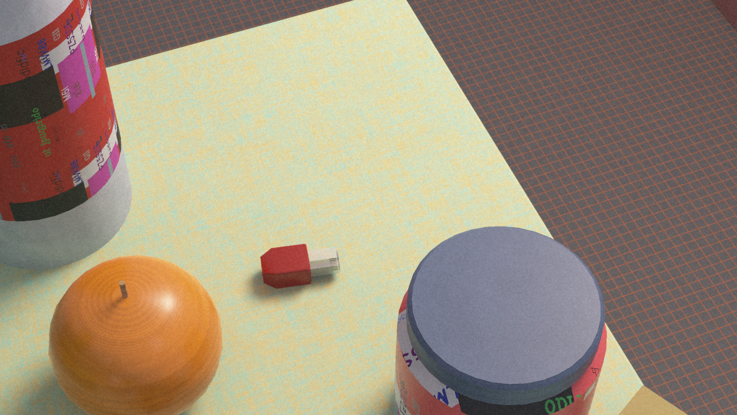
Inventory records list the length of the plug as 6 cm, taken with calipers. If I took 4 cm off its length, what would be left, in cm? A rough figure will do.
2 cm
